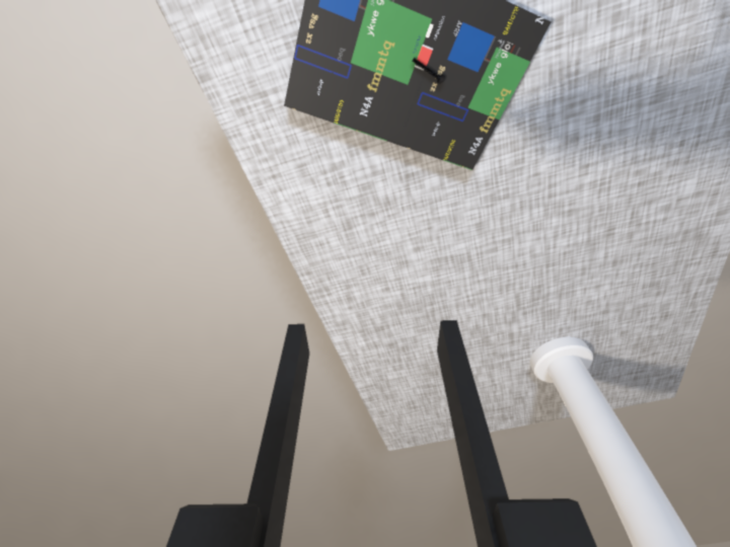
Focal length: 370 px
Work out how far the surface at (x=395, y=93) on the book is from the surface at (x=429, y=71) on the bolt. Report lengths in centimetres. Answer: 3.4 cm.
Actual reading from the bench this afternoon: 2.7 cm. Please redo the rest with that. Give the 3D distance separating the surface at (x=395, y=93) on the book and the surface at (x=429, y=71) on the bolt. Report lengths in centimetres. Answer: 2.7 cm.
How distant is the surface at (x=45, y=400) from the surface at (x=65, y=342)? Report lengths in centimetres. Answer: 36.6 cm.
